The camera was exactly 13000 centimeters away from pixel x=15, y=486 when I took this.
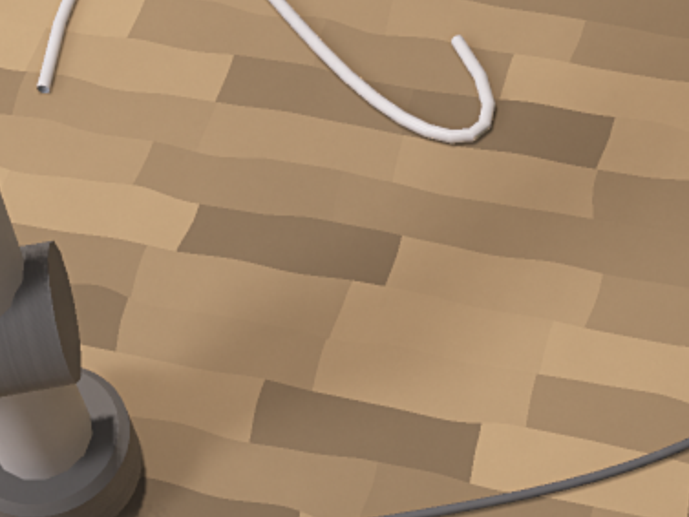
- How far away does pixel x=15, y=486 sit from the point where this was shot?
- I think there's been a mix-up: it looks like 79.7 centimeters, not 13000 centimeters.
